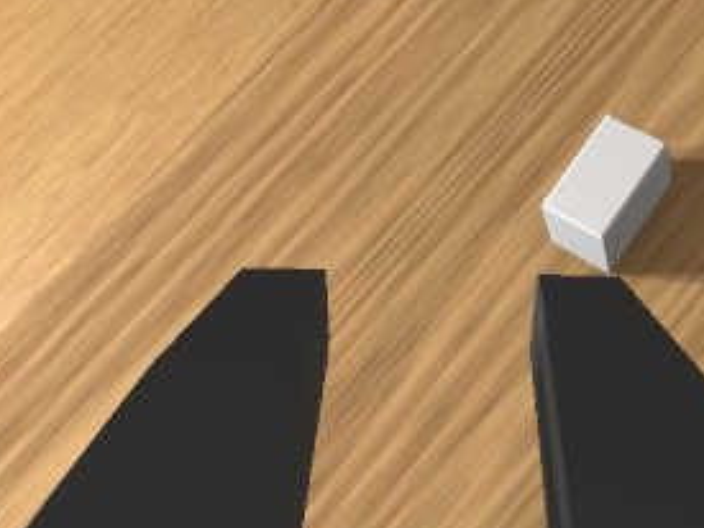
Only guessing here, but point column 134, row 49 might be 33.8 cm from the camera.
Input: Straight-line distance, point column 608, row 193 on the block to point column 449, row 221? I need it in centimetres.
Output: 8.8 cm
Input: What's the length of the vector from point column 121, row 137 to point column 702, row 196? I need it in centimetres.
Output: 105.7 cm
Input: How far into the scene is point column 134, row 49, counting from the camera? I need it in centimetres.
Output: 141.8 cm
